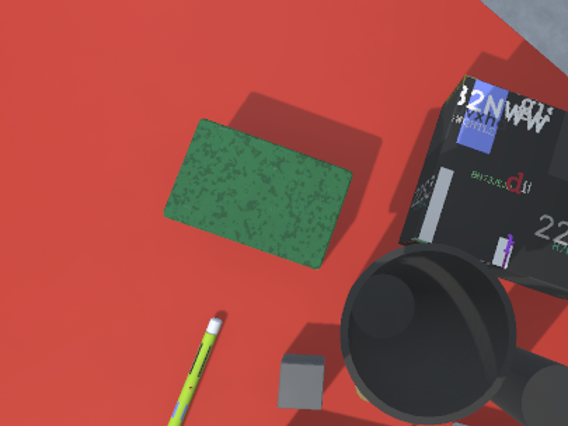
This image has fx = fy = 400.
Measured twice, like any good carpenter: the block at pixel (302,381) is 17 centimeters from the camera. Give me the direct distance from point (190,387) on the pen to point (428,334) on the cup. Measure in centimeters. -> 11
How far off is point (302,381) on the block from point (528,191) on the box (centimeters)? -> 12.7
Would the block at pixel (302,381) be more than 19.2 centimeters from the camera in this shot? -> No.
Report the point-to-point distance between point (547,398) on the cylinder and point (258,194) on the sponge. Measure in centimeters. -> 13.2
